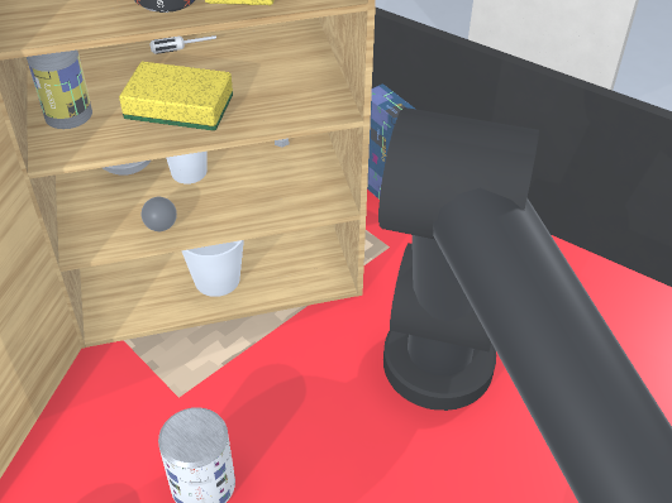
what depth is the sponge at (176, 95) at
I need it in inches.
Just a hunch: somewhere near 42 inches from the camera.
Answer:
37.7
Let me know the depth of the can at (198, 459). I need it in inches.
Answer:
35.5
